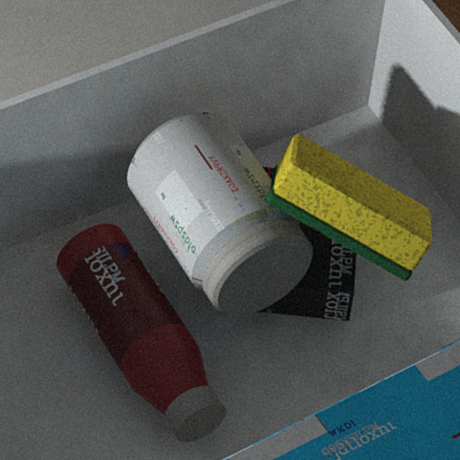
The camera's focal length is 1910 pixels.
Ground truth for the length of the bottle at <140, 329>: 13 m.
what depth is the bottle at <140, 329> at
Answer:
101.1 centimetres.
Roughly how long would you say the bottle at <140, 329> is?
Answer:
I think there's been a mix-up: it looks like 13.3 centimetres, not 13 m.
